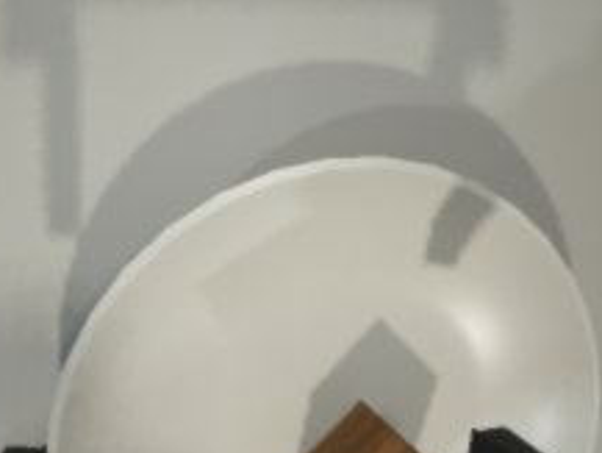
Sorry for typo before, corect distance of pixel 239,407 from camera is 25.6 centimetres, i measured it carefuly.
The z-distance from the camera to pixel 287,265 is 25.1 centimetres.
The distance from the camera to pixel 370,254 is 25.9 centimetres.
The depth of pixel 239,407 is 25.6 centimetres.
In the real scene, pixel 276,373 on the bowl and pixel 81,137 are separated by 13.5 centimetres, point to point.
